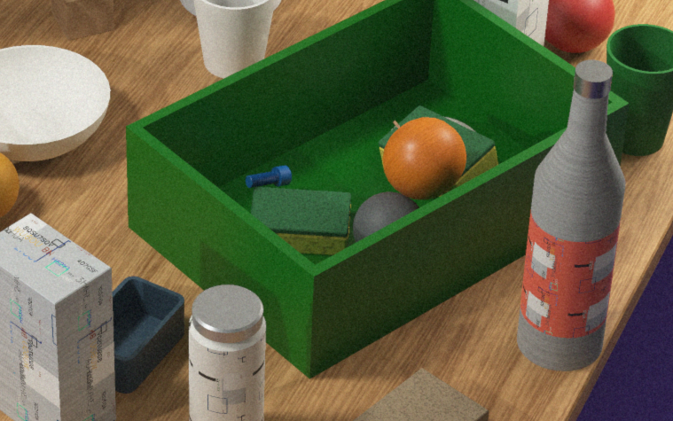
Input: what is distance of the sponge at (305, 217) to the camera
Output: That's 2.3 meters.
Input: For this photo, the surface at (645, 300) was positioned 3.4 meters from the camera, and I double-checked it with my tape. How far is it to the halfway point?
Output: Going by the figure you gave, it's 1.7 meters.
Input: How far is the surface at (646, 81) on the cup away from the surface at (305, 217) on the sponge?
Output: It comes to 0.4 meters.
